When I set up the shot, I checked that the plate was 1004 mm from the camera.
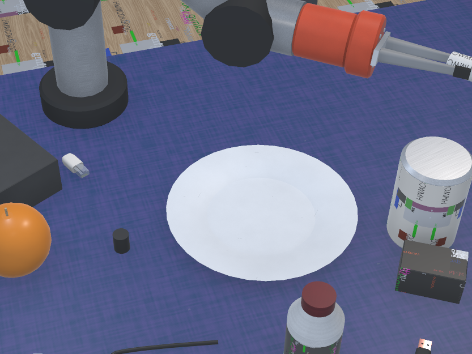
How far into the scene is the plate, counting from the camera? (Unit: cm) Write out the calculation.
Depth = 100.4 cm (as stated)
Answer: 100.4 cm
